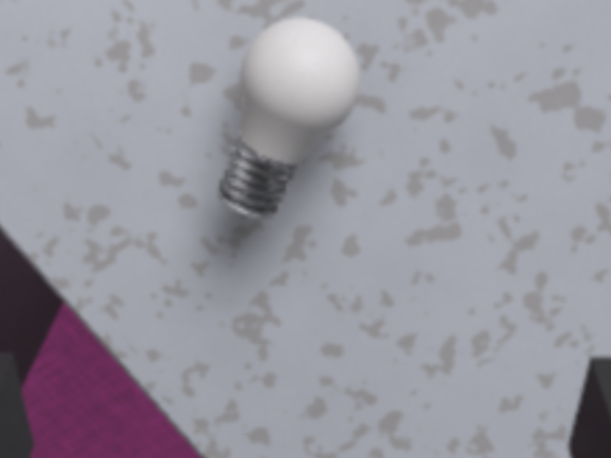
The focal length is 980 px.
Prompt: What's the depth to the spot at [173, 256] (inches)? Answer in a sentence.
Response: The depth is 9.1in.

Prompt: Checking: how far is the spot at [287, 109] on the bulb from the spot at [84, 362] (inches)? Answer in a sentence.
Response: I'd say 43.2in.

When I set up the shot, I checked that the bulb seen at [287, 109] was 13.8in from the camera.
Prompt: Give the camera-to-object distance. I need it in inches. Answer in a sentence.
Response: That's 13.8in.

